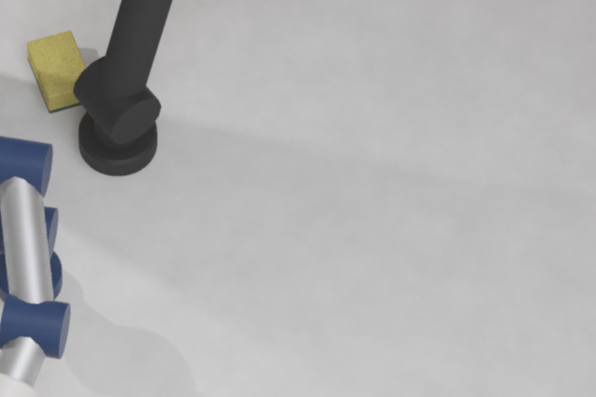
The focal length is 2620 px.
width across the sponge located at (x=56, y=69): 7cm.
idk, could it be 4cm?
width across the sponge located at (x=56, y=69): 7cm.
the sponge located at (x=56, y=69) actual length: 10cm.
